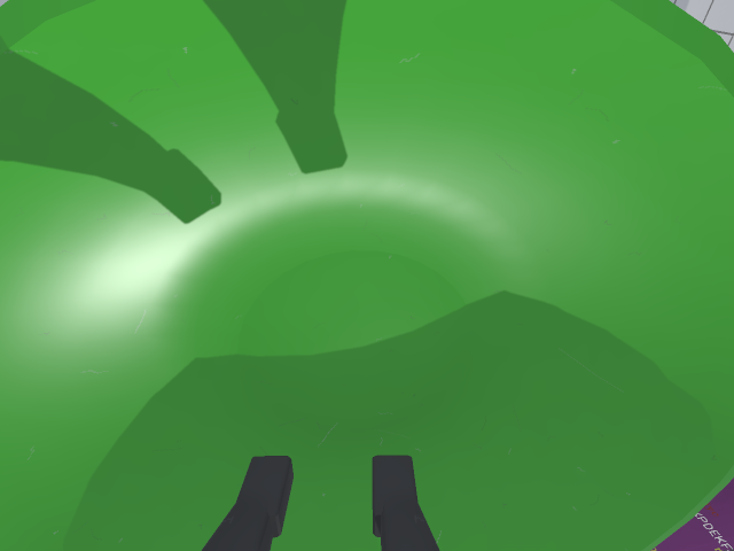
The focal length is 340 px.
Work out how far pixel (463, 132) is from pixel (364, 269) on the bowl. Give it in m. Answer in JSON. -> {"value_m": 0.047}
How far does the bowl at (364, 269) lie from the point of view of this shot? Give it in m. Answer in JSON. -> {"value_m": 0.103}
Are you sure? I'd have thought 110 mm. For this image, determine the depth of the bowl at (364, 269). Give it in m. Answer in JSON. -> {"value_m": 0.103}
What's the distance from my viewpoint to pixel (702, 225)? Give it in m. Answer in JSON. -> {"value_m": 0.069}
